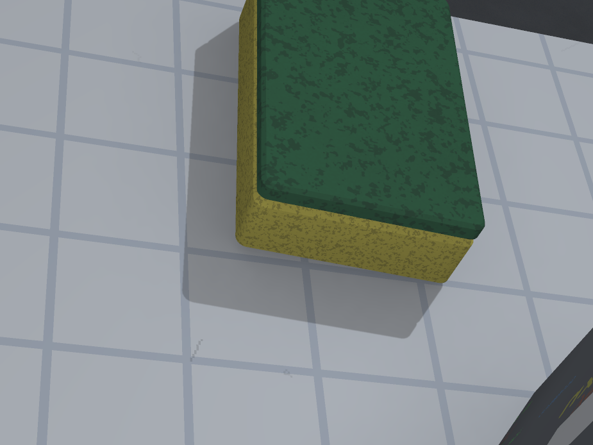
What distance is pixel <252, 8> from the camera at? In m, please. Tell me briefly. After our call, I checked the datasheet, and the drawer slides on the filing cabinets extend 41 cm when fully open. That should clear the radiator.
Somewhere near 0.335 meters.
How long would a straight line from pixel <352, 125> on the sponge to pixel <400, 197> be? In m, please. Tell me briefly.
0.025 meters or so.
